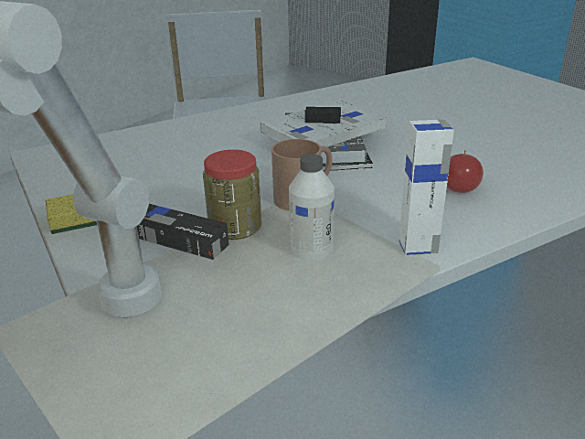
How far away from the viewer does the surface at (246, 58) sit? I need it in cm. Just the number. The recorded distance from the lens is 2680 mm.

268

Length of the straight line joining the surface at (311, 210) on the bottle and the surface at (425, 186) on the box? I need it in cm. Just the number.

15.4

